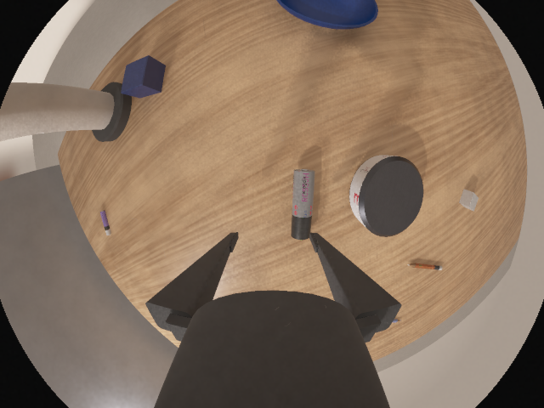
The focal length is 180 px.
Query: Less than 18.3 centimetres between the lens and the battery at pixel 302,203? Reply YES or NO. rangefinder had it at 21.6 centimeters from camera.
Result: NO.
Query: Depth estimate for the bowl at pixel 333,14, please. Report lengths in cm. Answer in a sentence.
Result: In camera coordinates, the bowl at pixel 333,14 has a depth of 14.9 centimetres.
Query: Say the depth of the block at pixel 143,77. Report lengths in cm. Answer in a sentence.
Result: The range from the camera to the block at pixel 143,77 is 15.6 centimetres.
